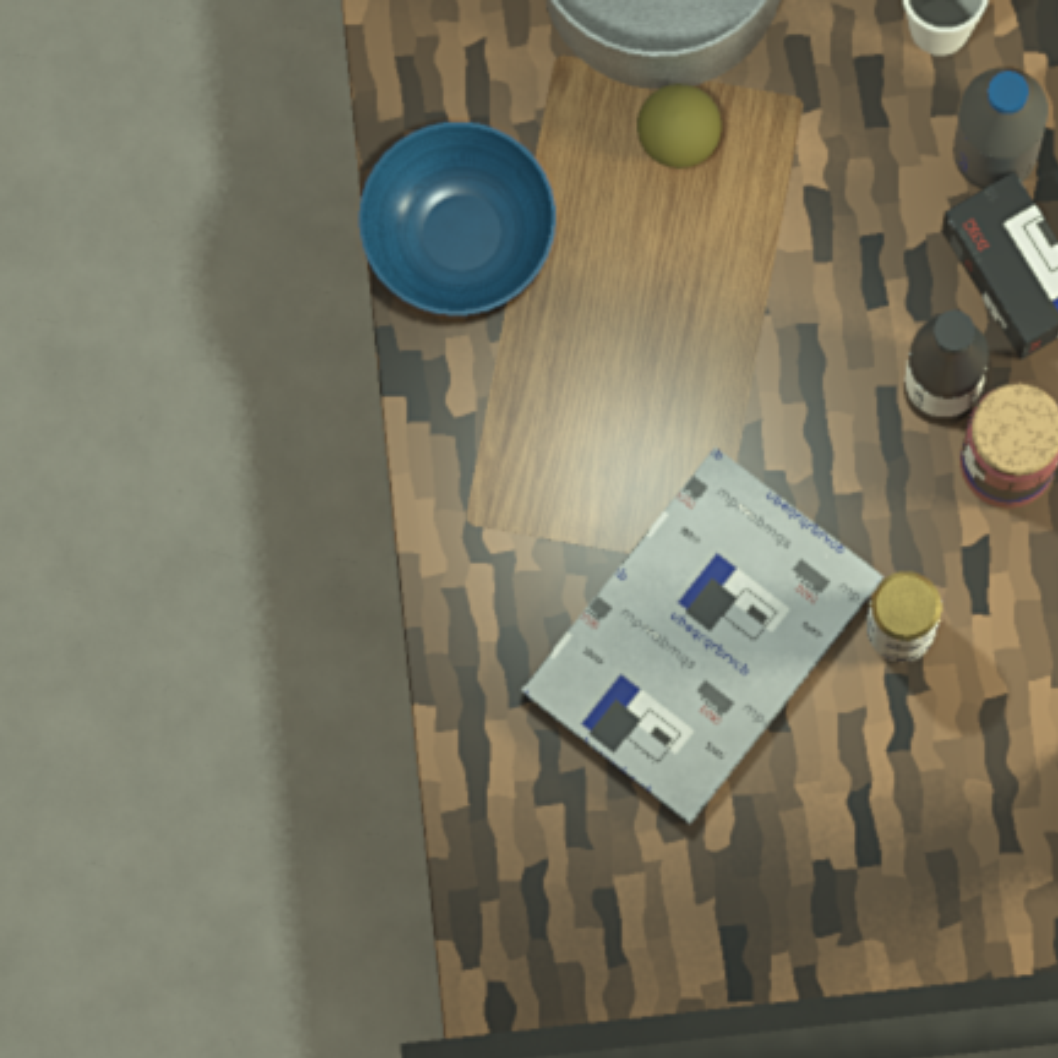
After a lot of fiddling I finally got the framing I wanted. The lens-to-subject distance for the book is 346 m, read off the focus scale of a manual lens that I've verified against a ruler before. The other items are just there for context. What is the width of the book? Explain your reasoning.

346 m can't be right, so I'll go by the picture.
Depth ≈ 345.5 cm
Edge pixels: (619, 569), (785, 699)
Size in the image = √((785 − 619)² + (699 − 569)²) = 211 px
Focal length ≈ 4450 px
Actual size = depth × size in the image / focal length = 345.5 × 211 / 4450 = 16.4 cm
